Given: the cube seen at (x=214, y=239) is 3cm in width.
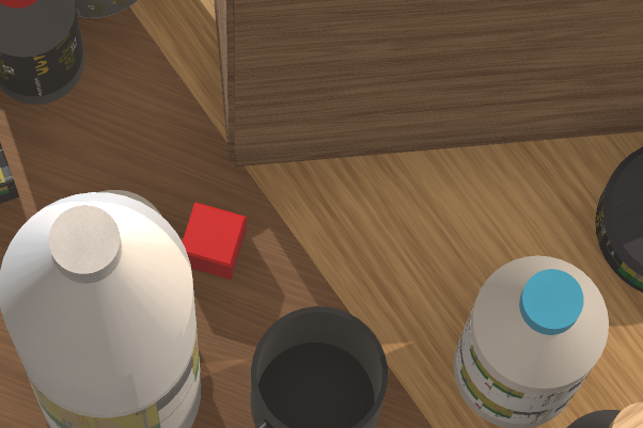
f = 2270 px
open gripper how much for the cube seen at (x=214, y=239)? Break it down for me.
Physical size = 3.0 cm, as given
No estimate is needed, so the answer is 3.0 cm.
